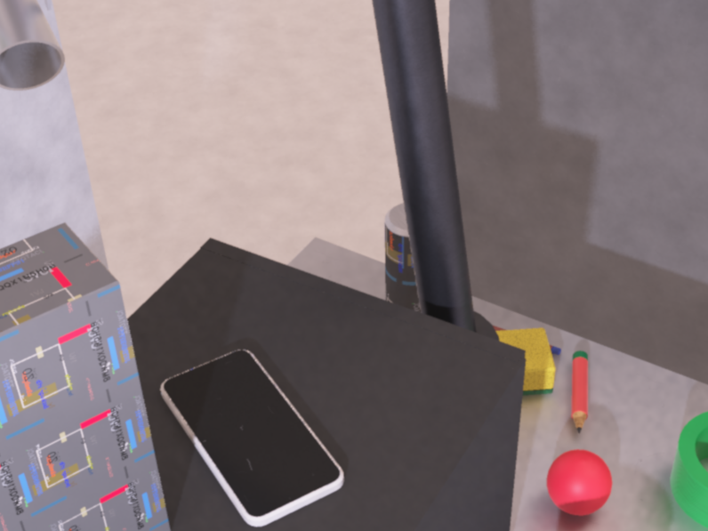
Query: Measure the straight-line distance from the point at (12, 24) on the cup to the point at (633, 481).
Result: Looks like 26.5 inches.
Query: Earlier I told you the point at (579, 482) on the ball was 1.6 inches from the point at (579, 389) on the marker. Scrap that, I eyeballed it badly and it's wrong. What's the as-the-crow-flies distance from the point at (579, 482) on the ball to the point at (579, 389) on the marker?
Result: About 5.8 inches, straight-line.
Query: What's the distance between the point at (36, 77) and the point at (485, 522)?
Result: 22.1 inches
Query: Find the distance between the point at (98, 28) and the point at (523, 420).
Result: It comes to 91.9 inches.
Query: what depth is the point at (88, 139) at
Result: That's 110.1 inches.
